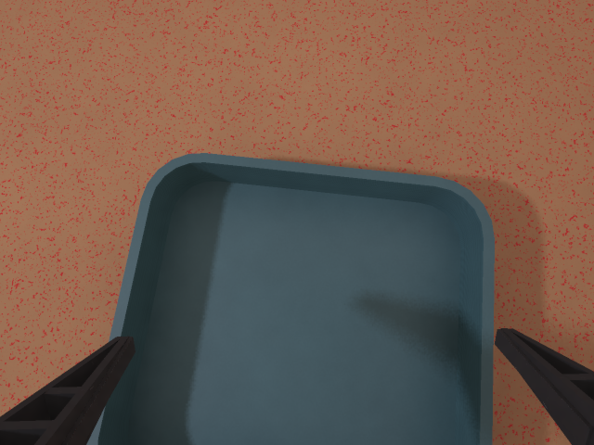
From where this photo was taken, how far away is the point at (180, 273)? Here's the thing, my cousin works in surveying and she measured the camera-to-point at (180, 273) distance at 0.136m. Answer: 0.136m
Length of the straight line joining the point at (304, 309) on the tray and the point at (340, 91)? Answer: 0.086m
